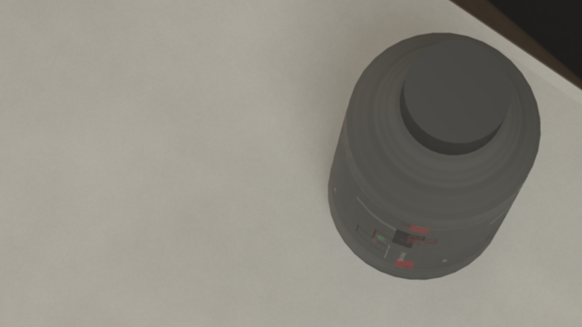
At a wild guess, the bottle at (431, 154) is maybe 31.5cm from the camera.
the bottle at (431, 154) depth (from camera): 77.3cm.
